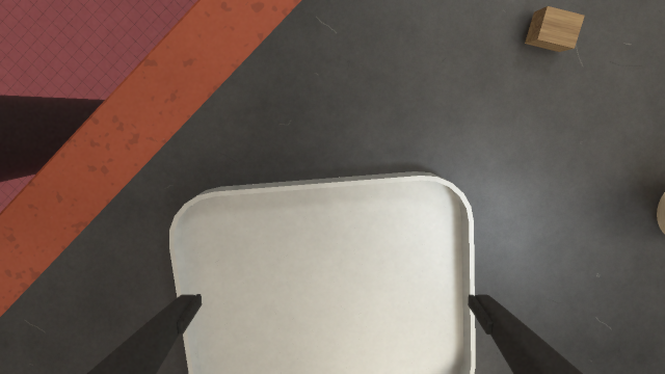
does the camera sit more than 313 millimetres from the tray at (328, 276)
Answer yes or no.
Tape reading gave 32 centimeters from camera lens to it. yes
